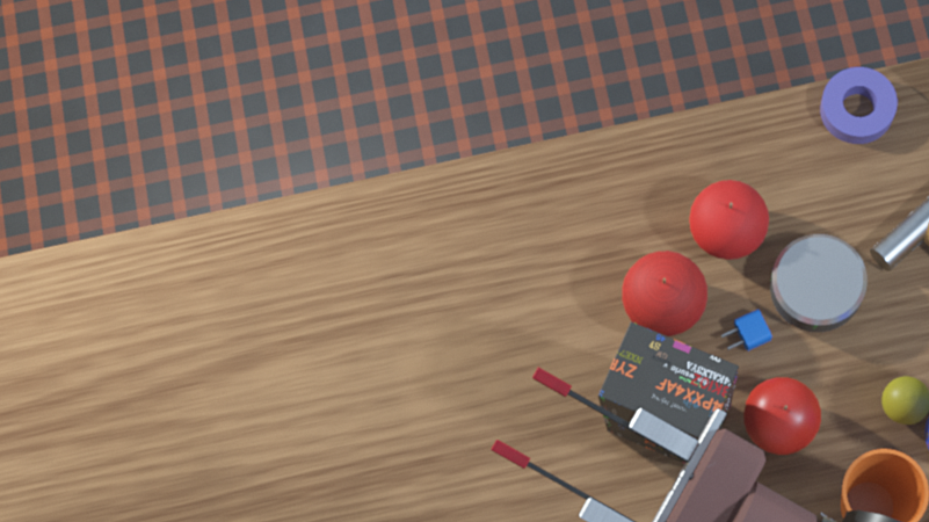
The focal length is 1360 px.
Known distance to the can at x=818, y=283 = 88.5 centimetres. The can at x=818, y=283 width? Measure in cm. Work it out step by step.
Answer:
Distance: about 88.5 cm (from the question)
Endpoints: (776, 262), (859, 304)
Apparent size = sqrt((859 - 776)^2 + (304 - 262)^2) = 93 px
Actual size = distance * apparent size / focal length = 88.5 * 93 / 1360 = 6.1 cm
